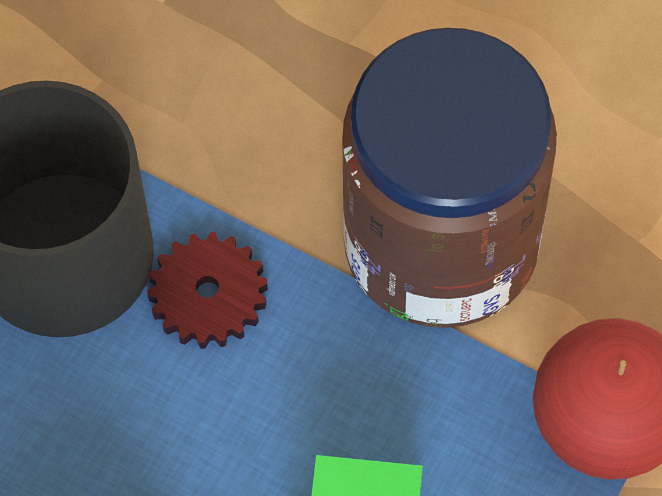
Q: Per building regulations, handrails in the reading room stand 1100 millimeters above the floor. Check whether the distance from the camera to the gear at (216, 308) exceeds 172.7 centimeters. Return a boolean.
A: False
